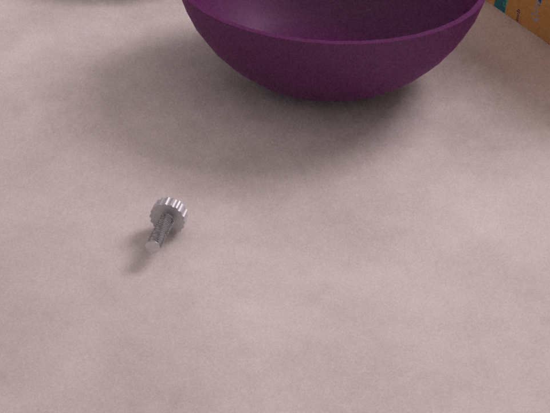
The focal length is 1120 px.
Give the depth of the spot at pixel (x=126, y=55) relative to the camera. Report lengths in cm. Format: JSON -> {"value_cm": 56.9}
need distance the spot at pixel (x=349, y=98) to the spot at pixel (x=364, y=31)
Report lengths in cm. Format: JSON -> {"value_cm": 8.2}
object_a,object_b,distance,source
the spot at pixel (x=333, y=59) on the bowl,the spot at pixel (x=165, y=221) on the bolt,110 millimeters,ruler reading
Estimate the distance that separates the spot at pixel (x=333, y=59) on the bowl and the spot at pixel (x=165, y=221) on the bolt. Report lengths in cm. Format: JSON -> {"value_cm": 11}
